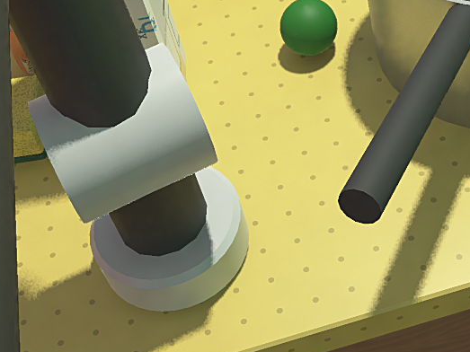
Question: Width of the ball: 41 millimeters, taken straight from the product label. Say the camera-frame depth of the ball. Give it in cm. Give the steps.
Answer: Actual size ≈ 4.1 cm (from the question)
Edges: (288, 46), (328, 6)
Size in the image = sqrt((328 - 288)^2 + (46 - 6)^2) = 57 px
Focal length ≈ 930 px
Distance from the camera = focal length * actual size / size in the image = 930 * 4.1 / 57 = 66.9 cm
